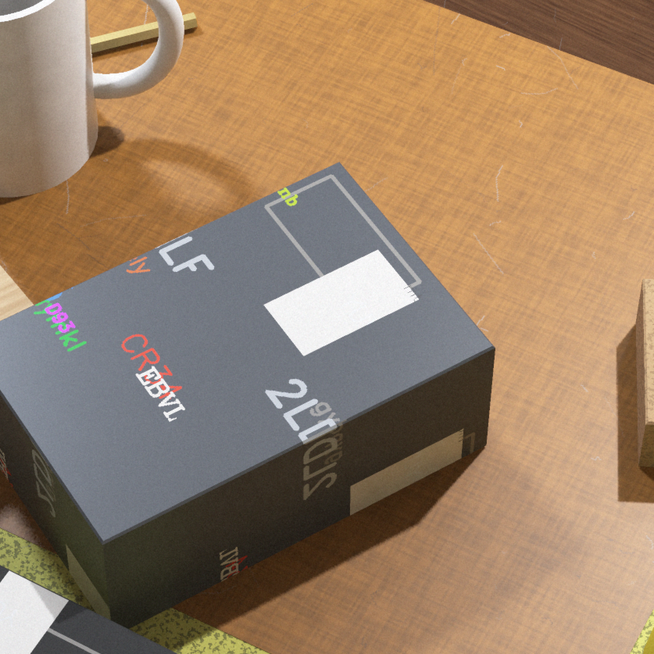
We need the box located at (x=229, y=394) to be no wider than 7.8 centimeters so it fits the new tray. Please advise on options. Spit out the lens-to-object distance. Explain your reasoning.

True size ≈ 11.7 cm
Edges: (161, 245), (310, 535)
Size in the image = sqrt((310 - 161)^2 + (535 - 245)^2) = 326 px
Focal length ≈ 2660 px
Distance = focal length * true size / size in the image = 2660 * 11.7 / 326 = 95.5 cm
